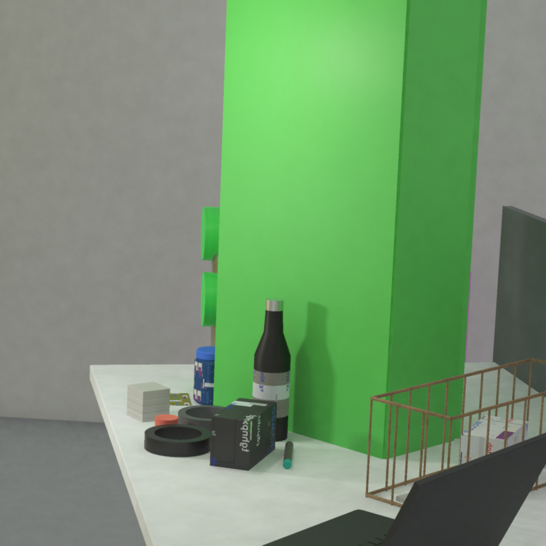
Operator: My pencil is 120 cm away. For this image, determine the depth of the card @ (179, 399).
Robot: 277 cm
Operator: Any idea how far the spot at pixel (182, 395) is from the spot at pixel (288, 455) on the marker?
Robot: 44 cm
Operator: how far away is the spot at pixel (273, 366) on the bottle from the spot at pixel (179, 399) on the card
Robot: 32 cm
